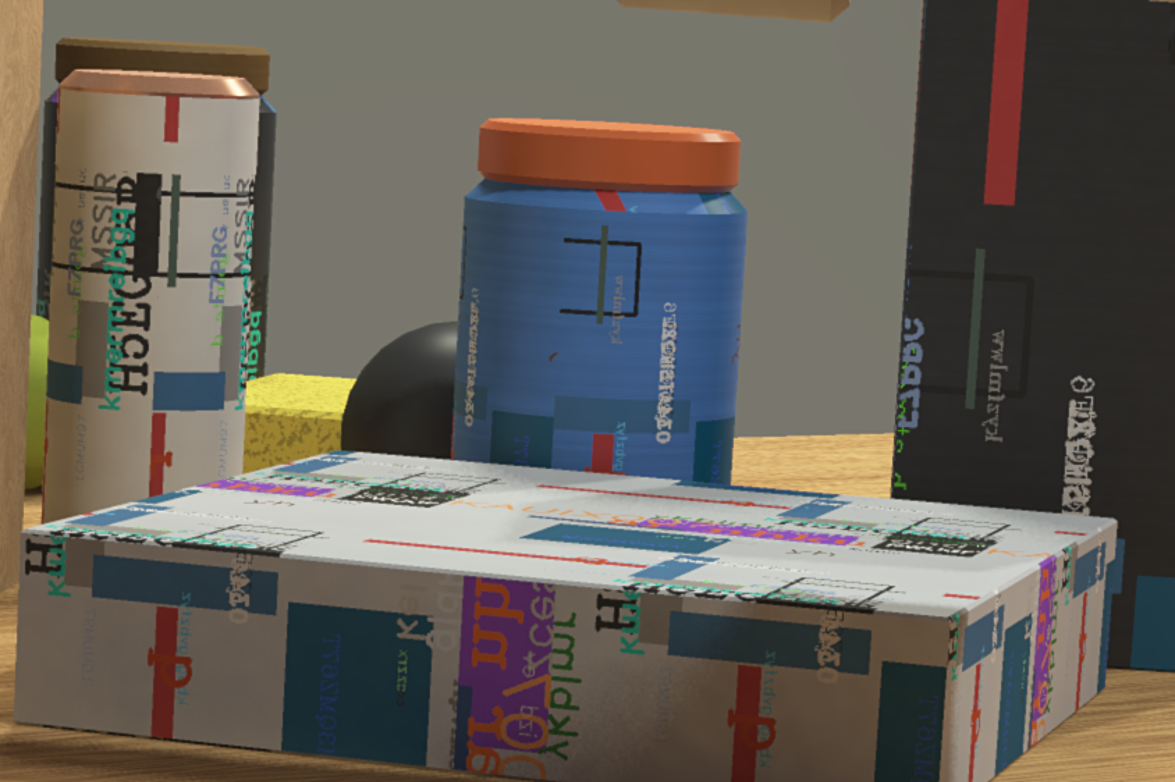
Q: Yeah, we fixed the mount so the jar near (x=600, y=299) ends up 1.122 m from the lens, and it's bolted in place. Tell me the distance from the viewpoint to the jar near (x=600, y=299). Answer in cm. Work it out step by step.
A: Distance from the camera = 112.2 cm (given)
There's nothing to calculate: the depth is 112.2 cm.
